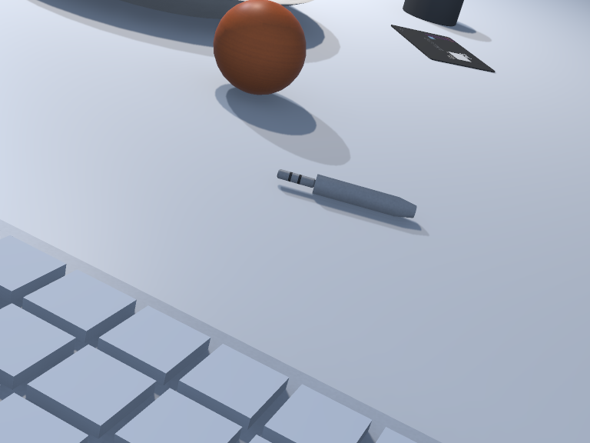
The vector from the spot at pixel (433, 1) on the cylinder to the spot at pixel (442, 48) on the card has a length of 10.3 cm.
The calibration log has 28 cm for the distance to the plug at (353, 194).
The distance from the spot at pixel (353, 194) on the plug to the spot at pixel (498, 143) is 15.1 cm.
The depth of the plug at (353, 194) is 28 cm.
